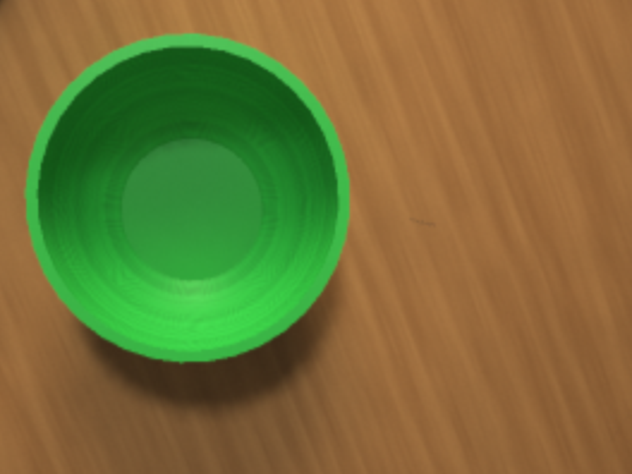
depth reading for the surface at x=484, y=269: 20.3 cm
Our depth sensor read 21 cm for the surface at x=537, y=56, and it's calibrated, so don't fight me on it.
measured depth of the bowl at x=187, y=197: 18.6 cm
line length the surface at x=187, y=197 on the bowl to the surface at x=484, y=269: 9.5 cm
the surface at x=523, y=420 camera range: 20.5 cm
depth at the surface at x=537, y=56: 21 cm
